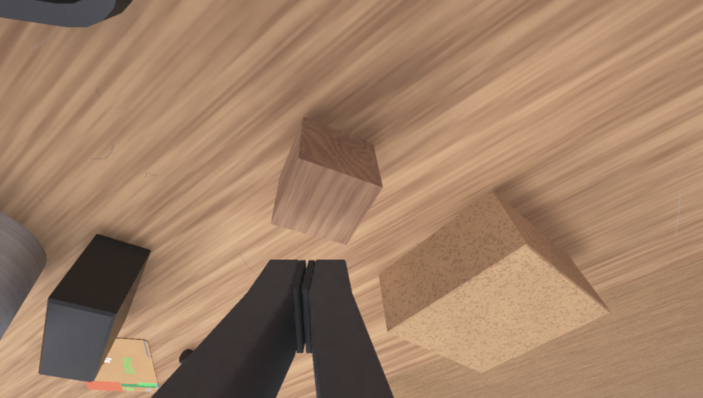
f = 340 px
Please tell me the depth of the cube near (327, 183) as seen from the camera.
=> 12.2 cm
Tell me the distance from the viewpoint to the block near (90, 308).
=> 14.8 cm
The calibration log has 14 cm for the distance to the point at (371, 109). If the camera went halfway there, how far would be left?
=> 7 cm
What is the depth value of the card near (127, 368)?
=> 26 cm
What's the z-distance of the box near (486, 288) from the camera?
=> 15.7 cm
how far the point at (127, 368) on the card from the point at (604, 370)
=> 262.2 cm
